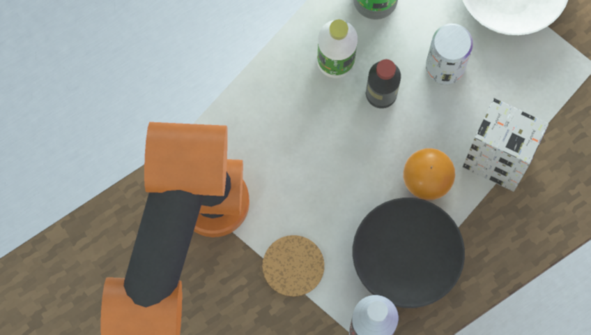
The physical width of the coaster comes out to 0.1 m.
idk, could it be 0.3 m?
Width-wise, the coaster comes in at 0.1 m.
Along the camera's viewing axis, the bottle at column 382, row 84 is 2.5 m out.
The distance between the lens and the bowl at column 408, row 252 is 2.6 m.
